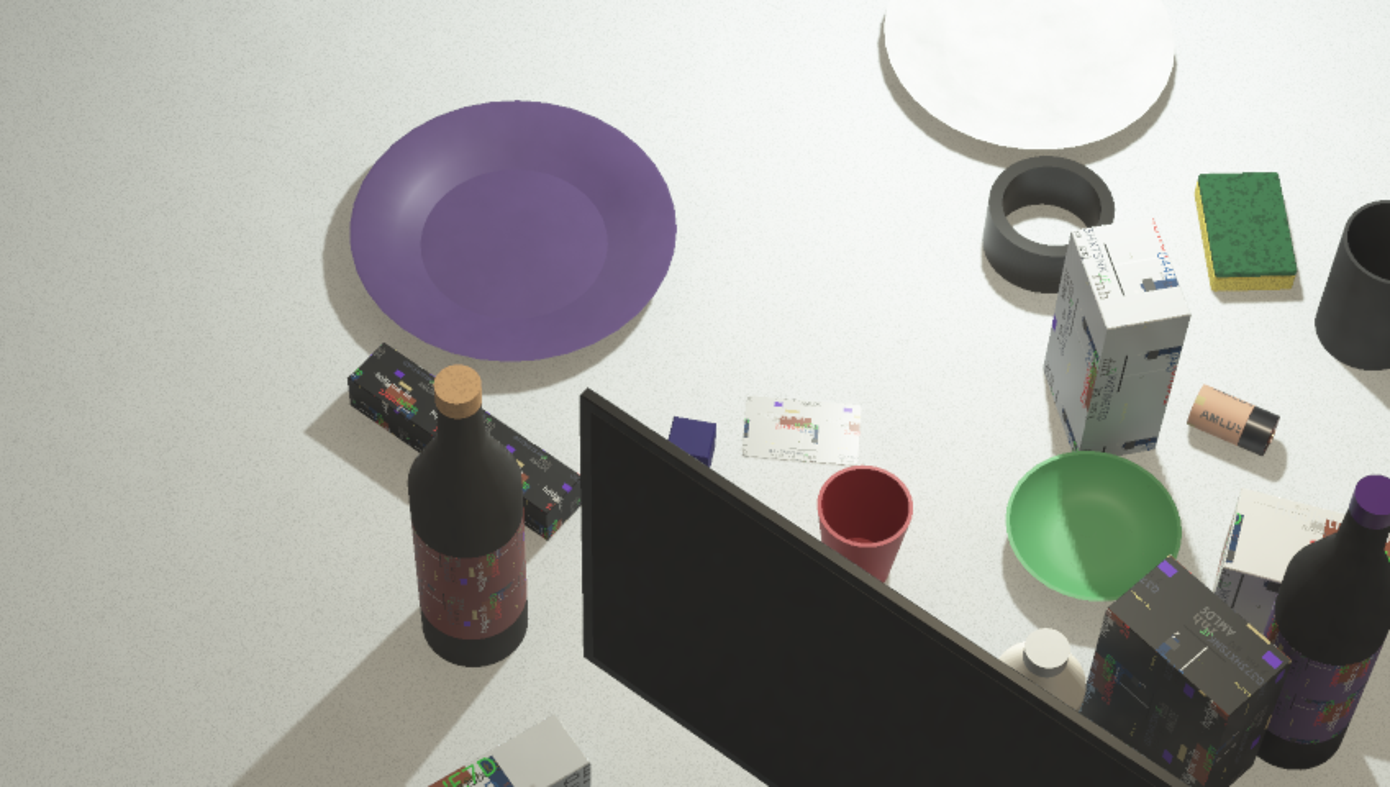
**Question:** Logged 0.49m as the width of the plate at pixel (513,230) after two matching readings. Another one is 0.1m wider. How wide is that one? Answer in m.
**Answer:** 0.59

